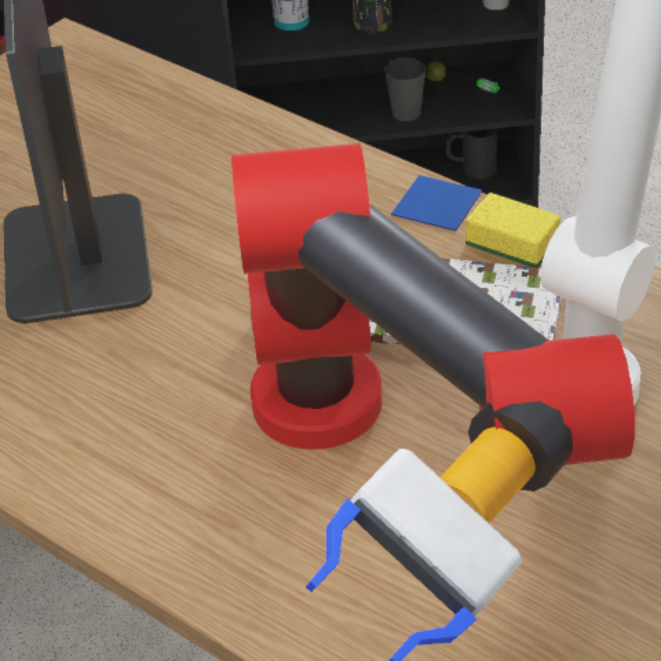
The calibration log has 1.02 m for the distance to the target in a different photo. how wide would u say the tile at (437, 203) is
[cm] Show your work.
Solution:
Distance from the camera ≈ 202.3 cm
Edge pixels: (406, 195), (468, 210)
Size in the image = √((468 − 406)² + (210 − 195)²) = 64 px
Focal length ≈ 1590 px
Physical size = distance from the camera × size in the image ÷ focal length = 202.3 × 64 ÷ 1590 = 8.1 cm
